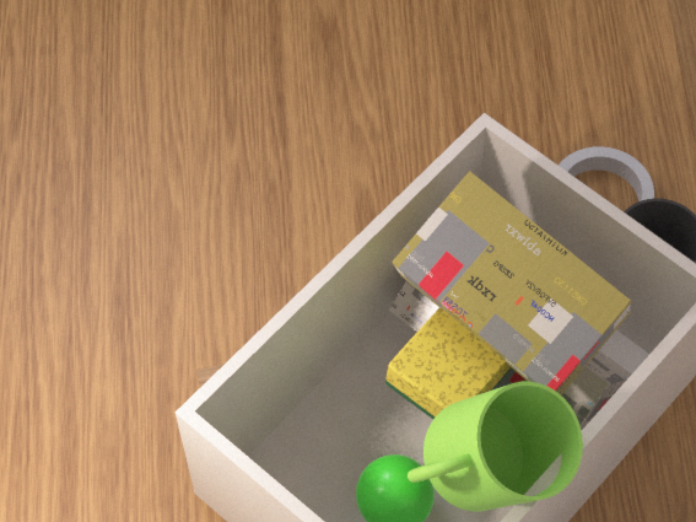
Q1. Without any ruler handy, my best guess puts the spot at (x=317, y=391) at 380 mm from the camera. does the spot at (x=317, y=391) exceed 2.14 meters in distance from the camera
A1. no

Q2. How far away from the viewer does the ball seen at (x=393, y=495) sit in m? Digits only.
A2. 1.43

